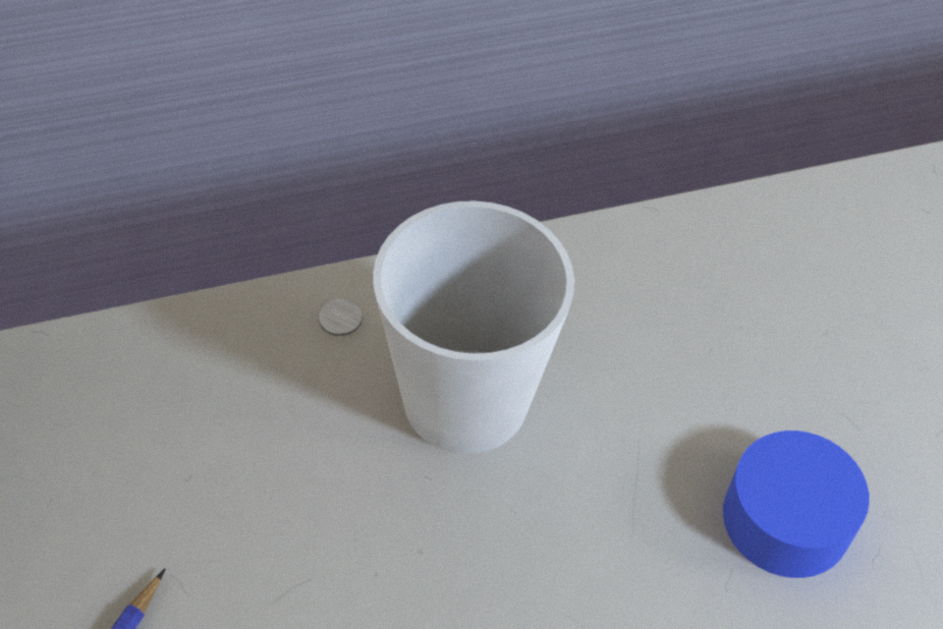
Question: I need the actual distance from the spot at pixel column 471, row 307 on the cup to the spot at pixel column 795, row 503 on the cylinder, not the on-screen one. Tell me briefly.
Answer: Estimated: 15.5 cm.

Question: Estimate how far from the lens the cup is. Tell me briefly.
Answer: Around 56.2 cm.

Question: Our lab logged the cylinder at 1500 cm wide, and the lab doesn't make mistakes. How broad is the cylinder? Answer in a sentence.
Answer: I think there's been a mix-up: it looks like 5.1 cm, not 1500 cm.

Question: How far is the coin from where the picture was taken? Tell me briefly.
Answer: Roughly 59.1 cm from the viewpoint.

